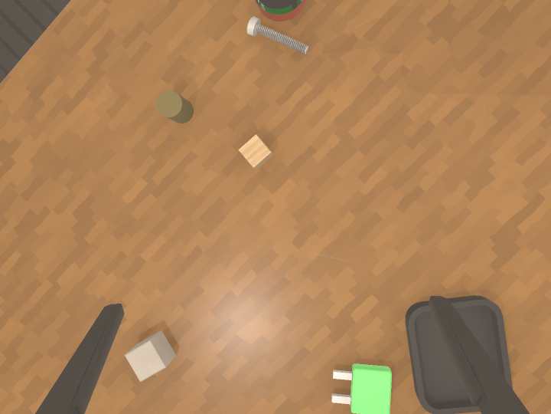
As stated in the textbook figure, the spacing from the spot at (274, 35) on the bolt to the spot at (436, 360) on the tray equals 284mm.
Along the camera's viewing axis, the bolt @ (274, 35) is 311mm out.
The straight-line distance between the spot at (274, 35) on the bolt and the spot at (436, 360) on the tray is 284mm.
